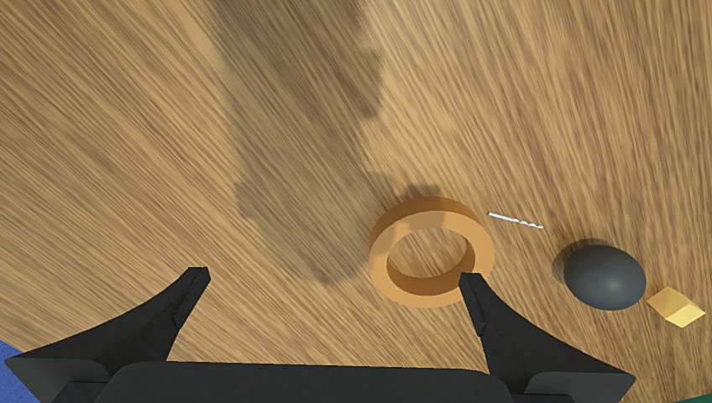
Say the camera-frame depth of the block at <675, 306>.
28.2 cm
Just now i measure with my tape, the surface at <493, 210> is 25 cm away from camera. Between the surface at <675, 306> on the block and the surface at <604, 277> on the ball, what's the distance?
11.7 cm
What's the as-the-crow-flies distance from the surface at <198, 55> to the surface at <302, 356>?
31.8 cm
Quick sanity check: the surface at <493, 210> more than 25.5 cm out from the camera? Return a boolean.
false
